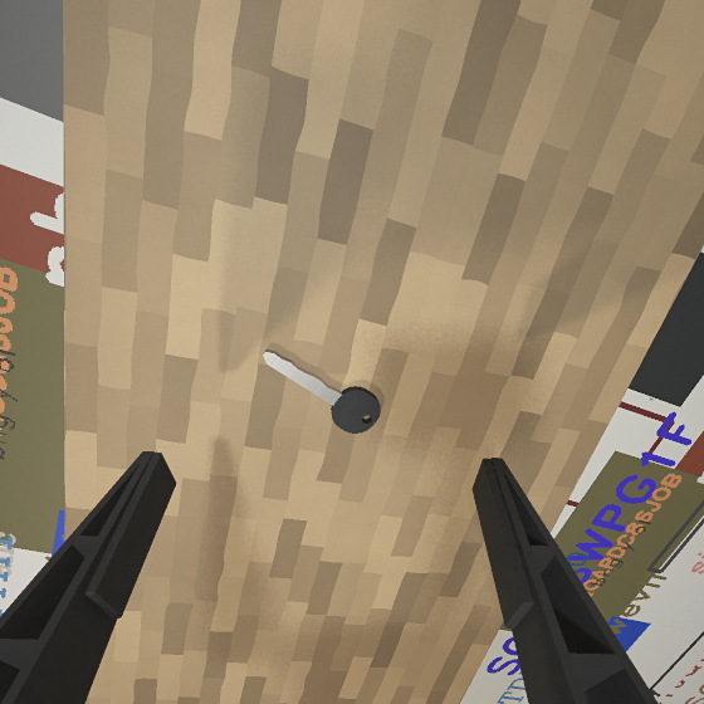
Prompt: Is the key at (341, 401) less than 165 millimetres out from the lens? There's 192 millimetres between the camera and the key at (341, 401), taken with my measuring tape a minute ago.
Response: no

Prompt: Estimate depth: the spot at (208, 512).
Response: 213 millimetres

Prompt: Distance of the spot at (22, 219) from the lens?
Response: 157 millimetres

